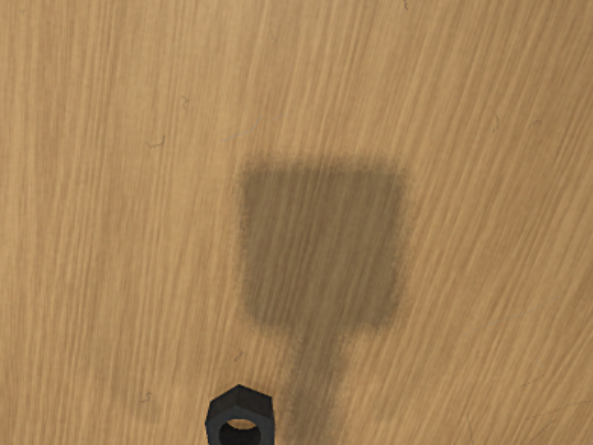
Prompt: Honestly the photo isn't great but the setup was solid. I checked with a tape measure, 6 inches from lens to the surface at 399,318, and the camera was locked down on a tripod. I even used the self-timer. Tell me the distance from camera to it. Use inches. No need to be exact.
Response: 6 inches

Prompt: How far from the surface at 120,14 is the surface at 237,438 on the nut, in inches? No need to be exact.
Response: 5 inches

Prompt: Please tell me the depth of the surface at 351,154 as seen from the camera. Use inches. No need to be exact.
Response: 5 inches

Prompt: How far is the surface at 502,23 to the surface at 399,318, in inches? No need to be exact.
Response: 3 inches

